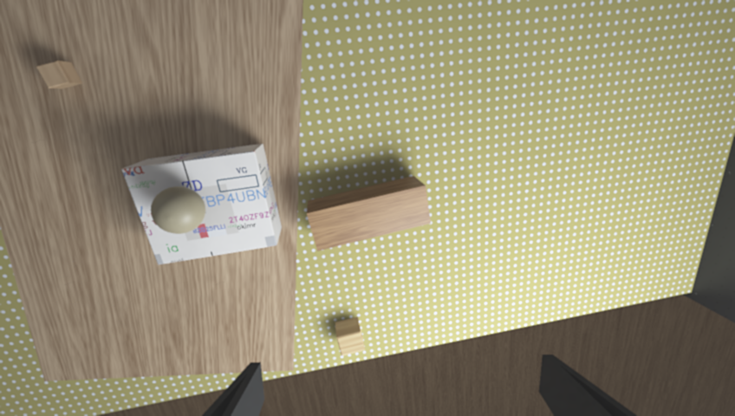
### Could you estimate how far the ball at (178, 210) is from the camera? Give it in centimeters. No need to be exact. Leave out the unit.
27

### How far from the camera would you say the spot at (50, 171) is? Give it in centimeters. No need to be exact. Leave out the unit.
33

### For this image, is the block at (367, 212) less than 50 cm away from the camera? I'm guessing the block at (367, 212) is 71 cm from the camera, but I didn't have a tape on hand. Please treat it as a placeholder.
Yep.

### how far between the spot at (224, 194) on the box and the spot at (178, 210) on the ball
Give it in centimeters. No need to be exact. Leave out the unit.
5

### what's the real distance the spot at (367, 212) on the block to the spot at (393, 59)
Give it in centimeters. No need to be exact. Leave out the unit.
17

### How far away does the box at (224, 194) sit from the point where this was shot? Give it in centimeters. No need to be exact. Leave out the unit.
31

